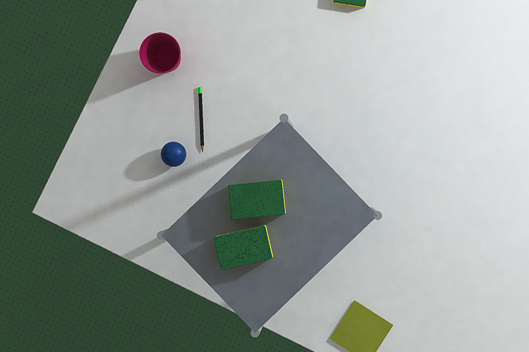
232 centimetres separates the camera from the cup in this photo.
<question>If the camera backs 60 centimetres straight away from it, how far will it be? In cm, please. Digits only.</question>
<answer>292</answer>
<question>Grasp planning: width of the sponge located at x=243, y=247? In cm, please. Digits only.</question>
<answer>7</answer>
